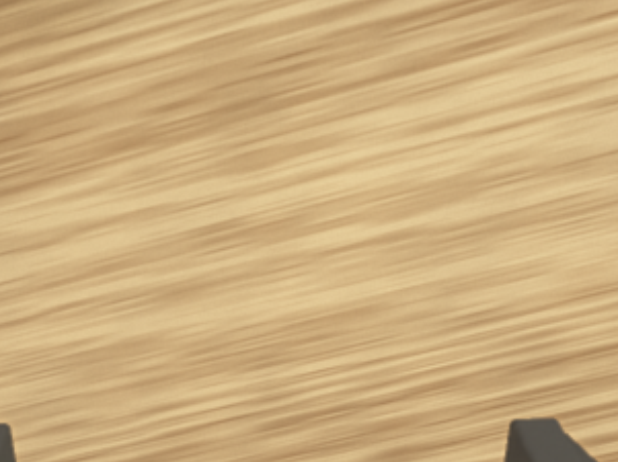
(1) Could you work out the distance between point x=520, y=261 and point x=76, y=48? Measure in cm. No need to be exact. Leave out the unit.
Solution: 17
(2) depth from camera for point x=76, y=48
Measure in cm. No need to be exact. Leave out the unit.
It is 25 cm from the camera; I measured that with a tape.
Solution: 25
